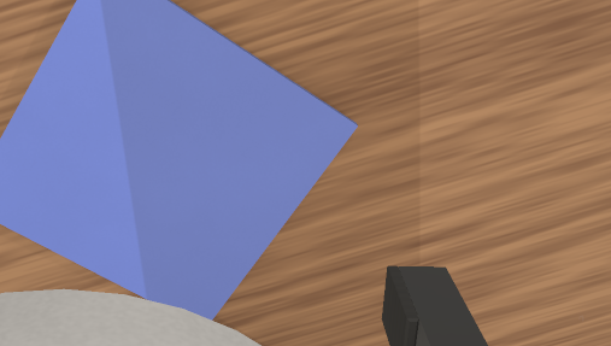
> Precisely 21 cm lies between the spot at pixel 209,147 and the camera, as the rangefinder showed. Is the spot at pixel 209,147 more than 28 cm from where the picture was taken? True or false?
false
